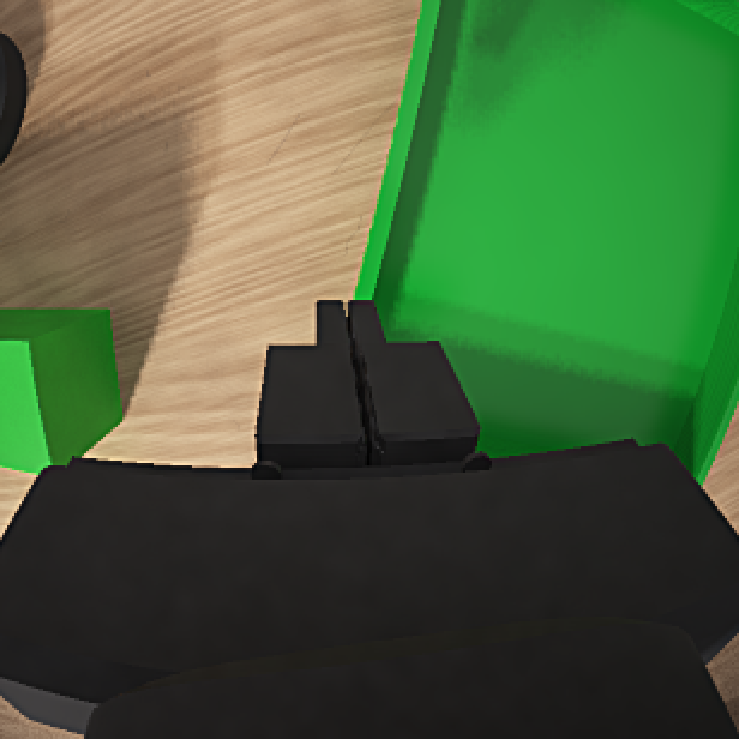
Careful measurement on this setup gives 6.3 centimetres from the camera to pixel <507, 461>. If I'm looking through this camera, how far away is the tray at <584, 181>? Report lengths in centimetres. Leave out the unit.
13.4

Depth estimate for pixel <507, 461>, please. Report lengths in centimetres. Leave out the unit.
6.3

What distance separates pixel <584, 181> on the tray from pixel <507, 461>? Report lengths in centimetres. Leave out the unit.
10.9

